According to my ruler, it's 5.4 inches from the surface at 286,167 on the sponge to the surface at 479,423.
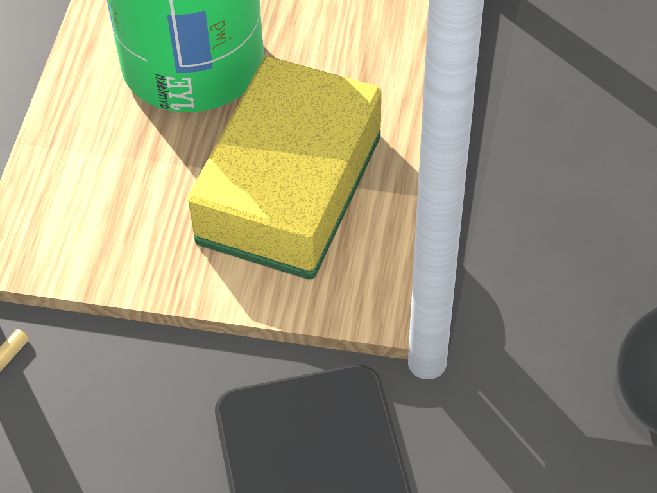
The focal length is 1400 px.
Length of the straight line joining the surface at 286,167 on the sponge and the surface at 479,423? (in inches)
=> 5.4
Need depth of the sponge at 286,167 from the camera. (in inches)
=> 23.8
